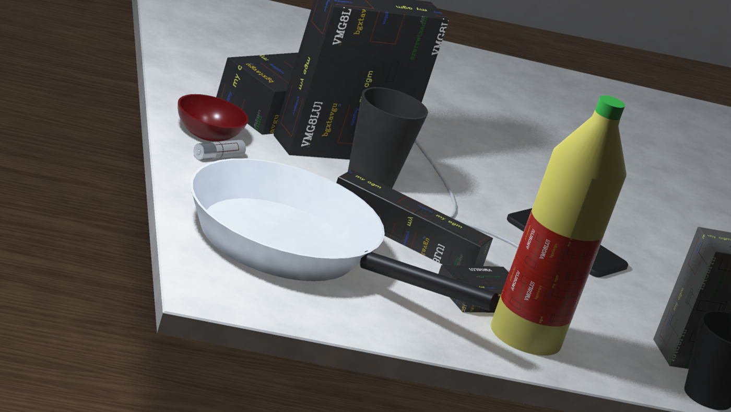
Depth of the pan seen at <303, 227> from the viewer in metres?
2.66

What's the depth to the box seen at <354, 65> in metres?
2.82

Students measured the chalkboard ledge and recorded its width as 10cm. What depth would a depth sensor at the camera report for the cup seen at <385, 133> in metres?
2.78

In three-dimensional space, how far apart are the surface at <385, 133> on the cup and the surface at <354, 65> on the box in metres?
0.1

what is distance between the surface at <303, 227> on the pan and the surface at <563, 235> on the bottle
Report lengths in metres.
0.35

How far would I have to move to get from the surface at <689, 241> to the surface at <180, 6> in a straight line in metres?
0.83

